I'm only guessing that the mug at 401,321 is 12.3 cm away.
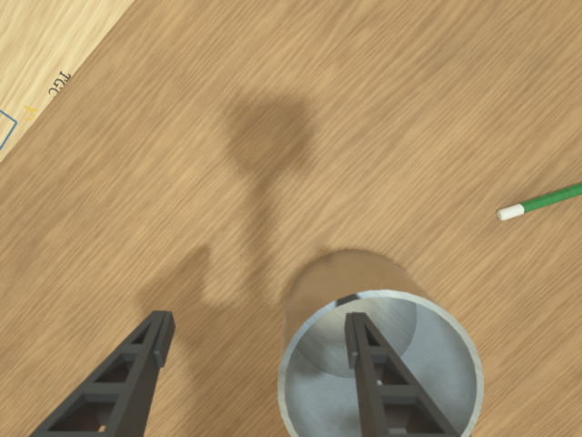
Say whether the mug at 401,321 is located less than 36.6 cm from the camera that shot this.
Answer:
Yes.
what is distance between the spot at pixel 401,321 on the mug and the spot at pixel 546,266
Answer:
10.2 cm.
